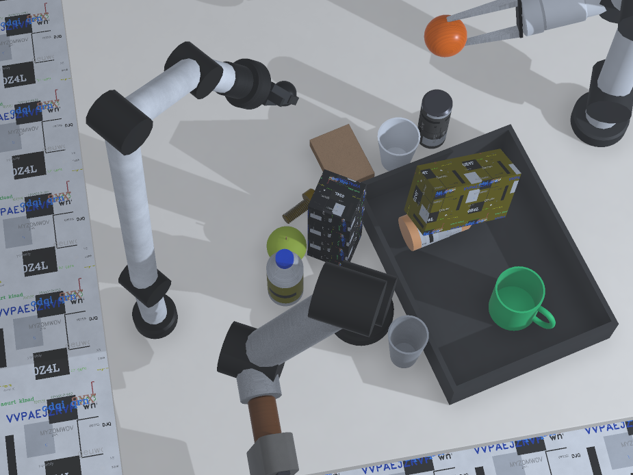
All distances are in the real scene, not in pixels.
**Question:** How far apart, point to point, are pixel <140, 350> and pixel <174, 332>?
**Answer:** Approx. 0.2 feet.

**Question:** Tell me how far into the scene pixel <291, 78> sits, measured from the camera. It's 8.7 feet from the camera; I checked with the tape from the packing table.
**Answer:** 8.7 feet.

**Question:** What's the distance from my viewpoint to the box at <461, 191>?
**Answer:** Approx. 7.7 feet.

